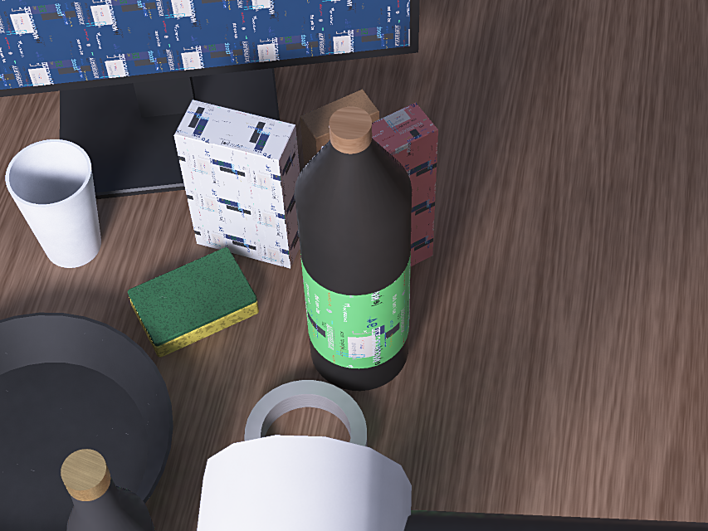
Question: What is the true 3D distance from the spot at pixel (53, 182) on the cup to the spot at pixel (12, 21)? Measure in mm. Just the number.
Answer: 149

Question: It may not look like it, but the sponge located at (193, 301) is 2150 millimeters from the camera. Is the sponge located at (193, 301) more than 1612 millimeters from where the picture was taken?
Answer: Yes

